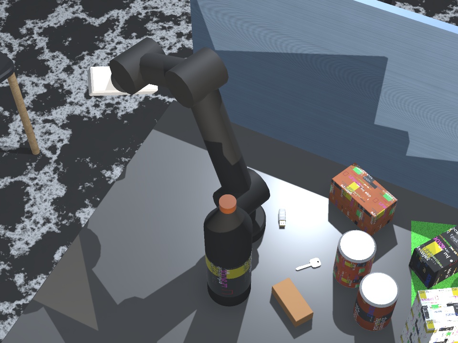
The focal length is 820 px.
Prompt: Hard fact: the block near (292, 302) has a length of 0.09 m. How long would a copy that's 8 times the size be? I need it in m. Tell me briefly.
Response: It works out to 0.72 m.

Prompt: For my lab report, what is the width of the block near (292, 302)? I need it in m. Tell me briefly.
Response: 0.04 m wide.

